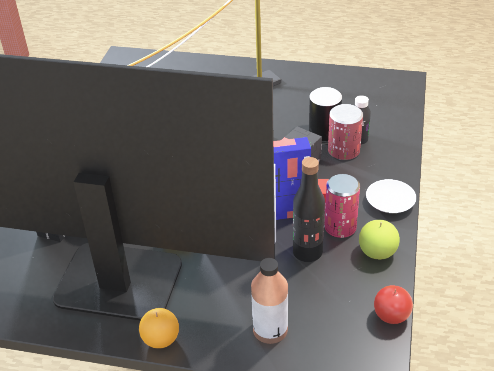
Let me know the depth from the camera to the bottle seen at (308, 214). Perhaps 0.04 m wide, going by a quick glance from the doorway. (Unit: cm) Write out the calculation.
Actual size ≈ 5.9 cm
Opposite edges: (293, 209), (324, 209)
Size in the image = 324 − 293 = 31 px
Focal length ≈ 750 px
Depth = focal length × actual size / size in the image = 750 × 5.9 / 31 = 142.7 cm
